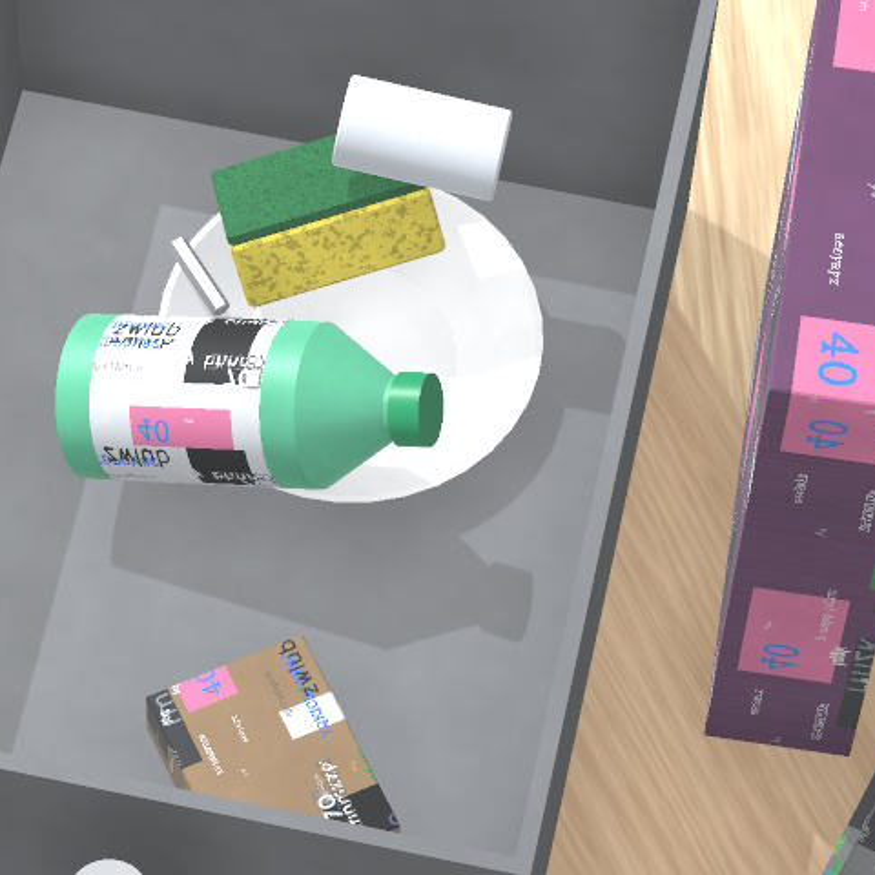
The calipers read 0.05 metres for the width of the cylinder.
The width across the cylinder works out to 0.05 metres.
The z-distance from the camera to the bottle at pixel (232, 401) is 2.68 metres.
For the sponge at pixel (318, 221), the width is 0.11 metres.
